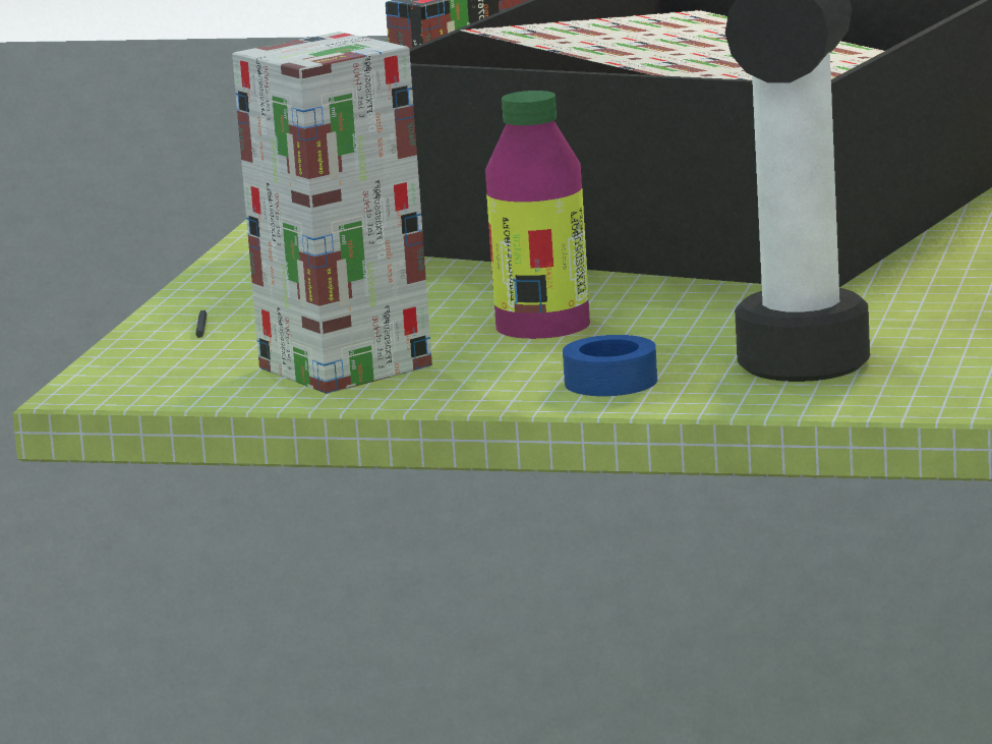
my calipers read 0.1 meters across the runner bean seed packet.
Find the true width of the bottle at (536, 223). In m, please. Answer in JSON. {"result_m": 0.05}
